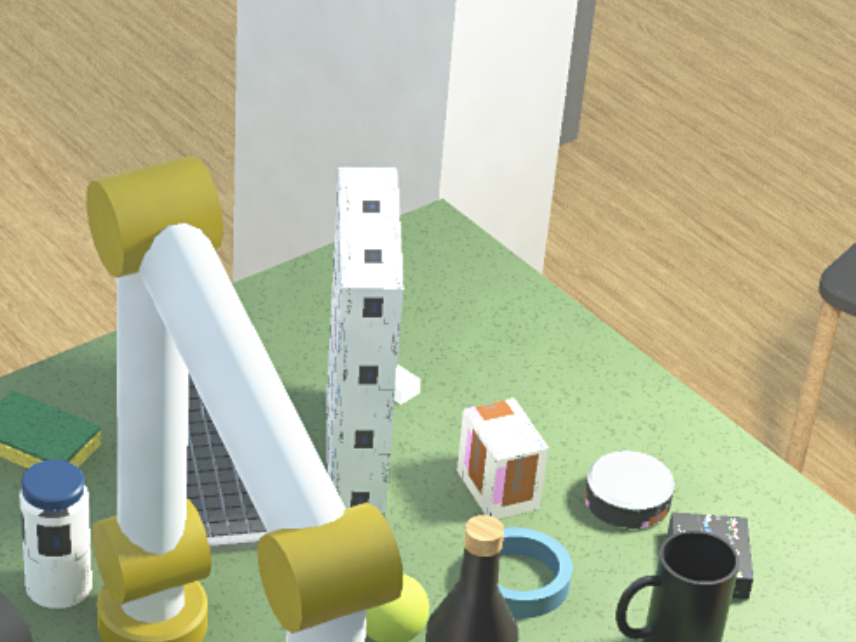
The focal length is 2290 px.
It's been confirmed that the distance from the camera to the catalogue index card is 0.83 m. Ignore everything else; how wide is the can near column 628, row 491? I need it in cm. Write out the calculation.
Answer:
Distance ≈ 224.2 cm
Edges: (586, 490), (673, 490)
Size in the image = 673 - 586 = 87 px
True size = distance × size in the image / focal length = 224.2 × 87 / 2290 = 8.5 cm
